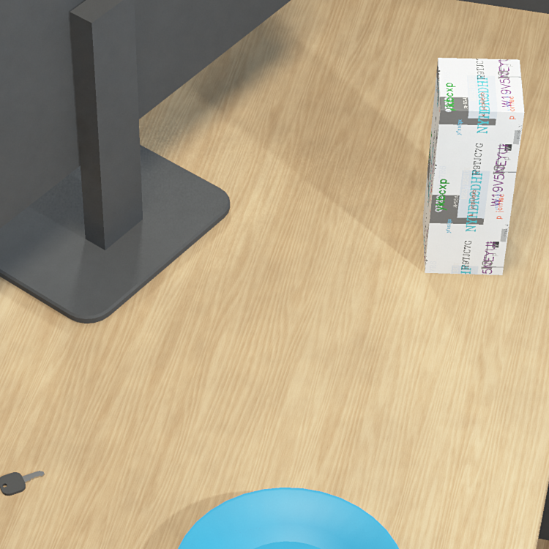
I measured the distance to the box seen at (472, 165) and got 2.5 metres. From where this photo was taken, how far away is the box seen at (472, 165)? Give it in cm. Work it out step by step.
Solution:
Depth ≈ 250.0 cm (given)
No estimate is needed, so the answer is 250.0 cm.
